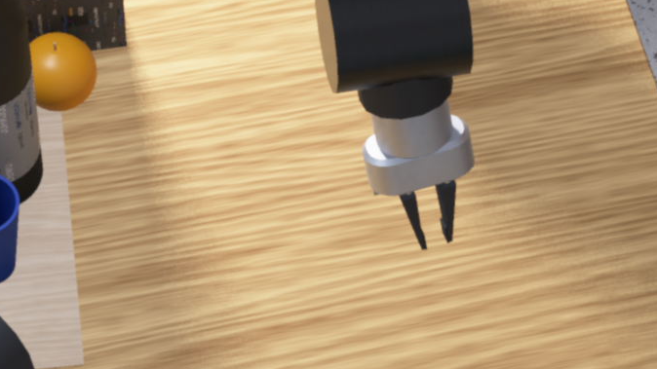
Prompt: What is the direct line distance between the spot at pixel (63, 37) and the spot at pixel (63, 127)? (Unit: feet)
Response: 0.3 feet

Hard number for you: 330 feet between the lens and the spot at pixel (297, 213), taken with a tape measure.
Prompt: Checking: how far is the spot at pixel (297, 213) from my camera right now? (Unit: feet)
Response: 330 feet can't be right. It looks like about 9.6 feet.

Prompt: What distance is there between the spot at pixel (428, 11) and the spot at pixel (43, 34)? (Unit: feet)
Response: 1.6 feet

